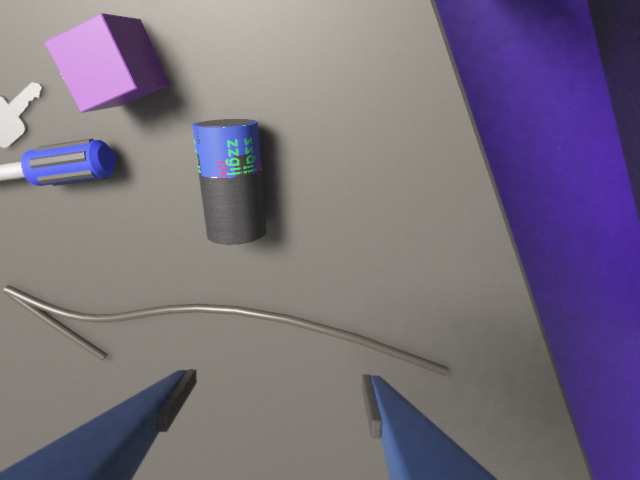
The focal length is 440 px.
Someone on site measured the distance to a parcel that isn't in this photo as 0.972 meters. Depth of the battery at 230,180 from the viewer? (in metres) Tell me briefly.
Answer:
Roughly 0.218 meters.
